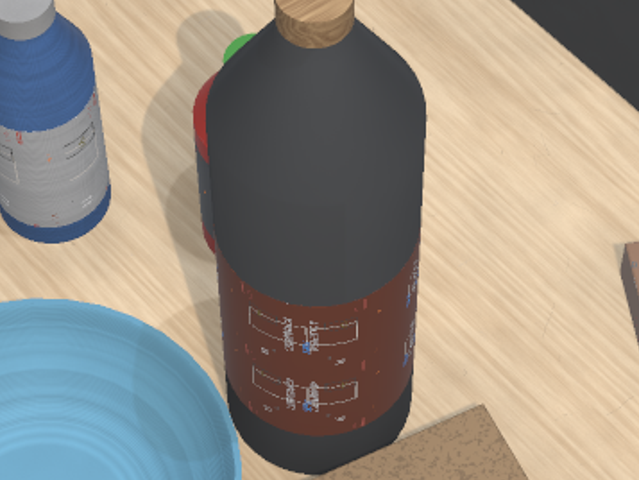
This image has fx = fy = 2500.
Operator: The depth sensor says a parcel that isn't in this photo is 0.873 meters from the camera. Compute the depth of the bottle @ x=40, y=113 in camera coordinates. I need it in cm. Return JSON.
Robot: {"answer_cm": 114.3}
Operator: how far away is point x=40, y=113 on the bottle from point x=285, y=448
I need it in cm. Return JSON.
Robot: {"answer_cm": 19}
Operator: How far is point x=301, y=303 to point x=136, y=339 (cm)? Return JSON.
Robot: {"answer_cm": 14.8}
